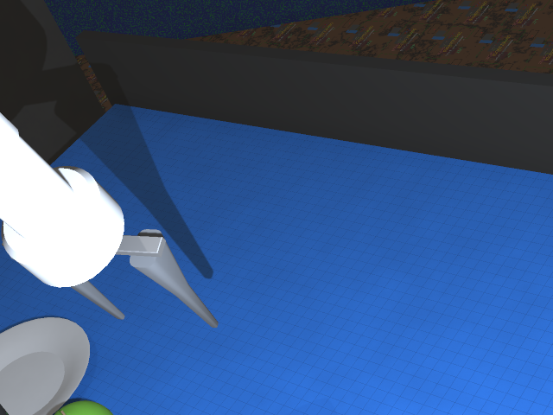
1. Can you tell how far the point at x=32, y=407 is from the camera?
About 114.4cm.
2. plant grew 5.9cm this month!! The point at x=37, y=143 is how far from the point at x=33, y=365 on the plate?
approx 50.9cm
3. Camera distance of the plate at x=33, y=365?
I'd estimate 119.9cm.
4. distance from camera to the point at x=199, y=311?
About 70.6cm from the camera.
